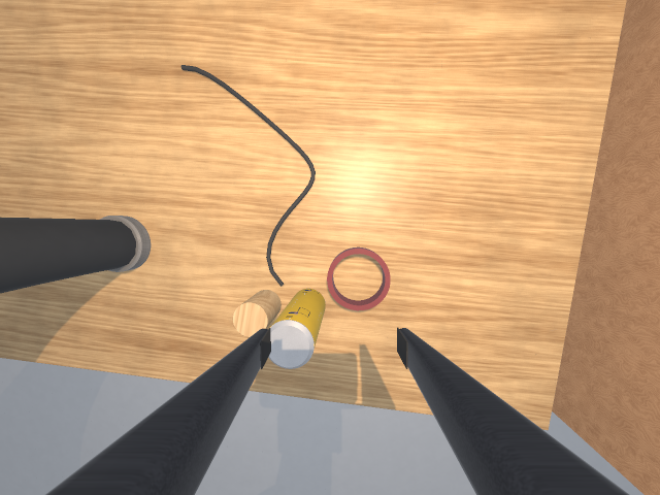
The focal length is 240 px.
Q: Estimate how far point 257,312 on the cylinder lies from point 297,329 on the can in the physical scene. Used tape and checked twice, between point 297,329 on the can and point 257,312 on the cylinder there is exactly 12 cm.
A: 12 cm
